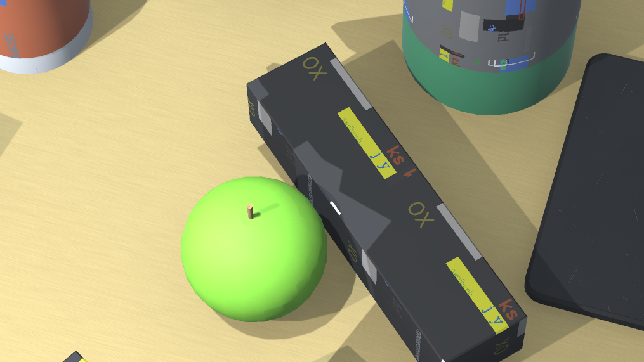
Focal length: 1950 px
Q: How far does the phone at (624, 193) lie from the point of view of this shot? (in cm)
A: Around 95.1 centimetres
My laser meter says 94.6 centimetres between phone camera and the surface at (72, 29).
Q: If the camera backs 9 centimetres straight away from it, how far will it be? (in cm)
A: 103.6 centimetres
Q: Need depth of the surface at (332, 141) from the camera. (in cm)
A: Around 89.7 centimetres
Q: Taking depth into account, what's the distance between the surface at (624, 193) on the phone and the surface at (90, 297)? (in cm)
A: Around 25.3 centimetres
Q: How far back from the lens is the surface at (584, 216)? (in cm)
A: Around 90.6 centimetres
